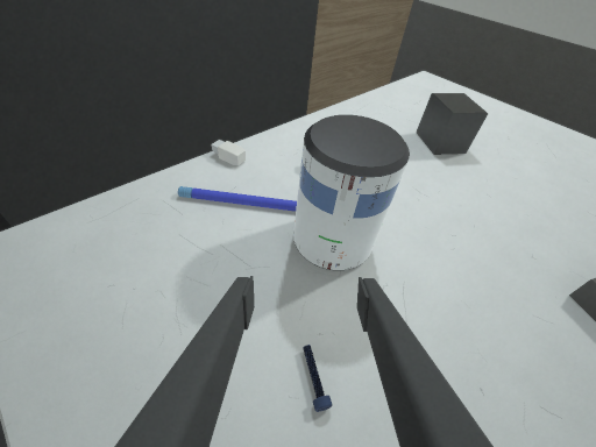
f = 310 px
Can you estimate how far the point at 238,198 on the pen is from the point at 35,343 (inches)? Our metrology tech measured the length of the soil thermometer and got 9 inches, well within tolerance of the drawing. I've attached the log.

7.4

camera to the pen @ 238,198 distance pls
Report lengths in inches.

12.2

